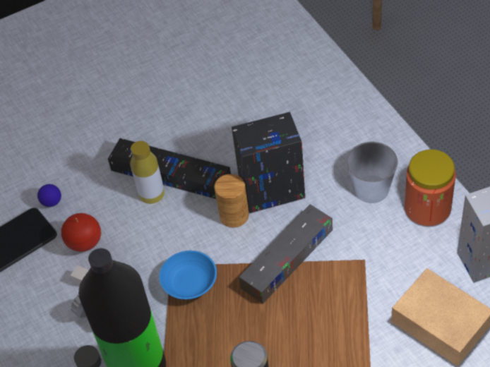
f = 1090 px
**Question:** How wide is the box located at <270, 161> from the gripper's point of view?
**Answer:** About 11 centimetres across.

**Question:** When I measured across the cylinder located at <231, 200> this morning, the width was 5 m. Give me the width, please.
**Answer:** About 5 centimetres, going by the photo. Is 5 m a typo?

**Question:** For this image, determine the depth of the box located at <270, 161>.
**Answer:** It's about 176 centimetres away.

